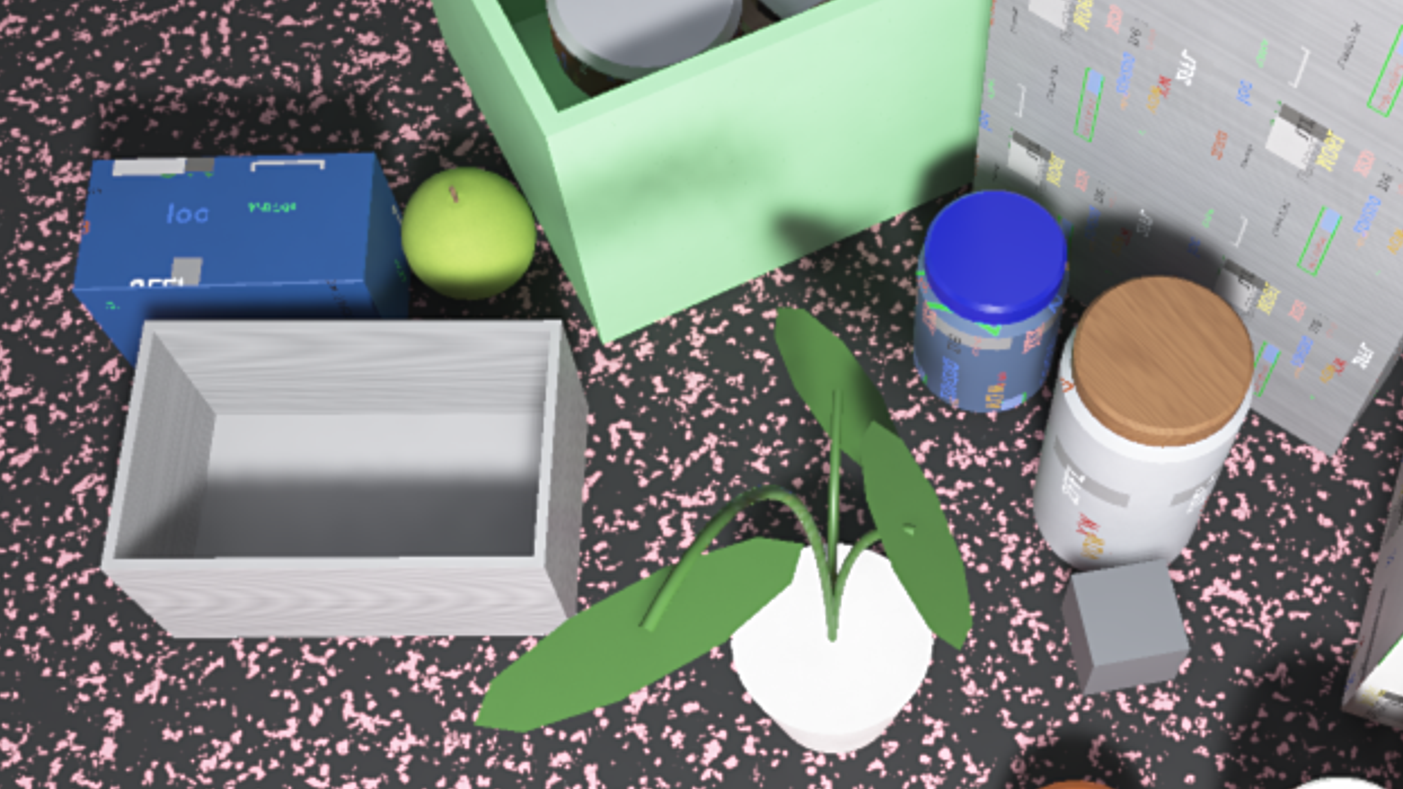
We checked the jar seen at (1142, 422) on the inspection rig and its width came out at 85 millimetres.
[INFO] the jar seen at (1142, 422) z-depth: 807 millimetres
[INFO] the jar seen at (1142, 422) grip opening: 85 millimetres
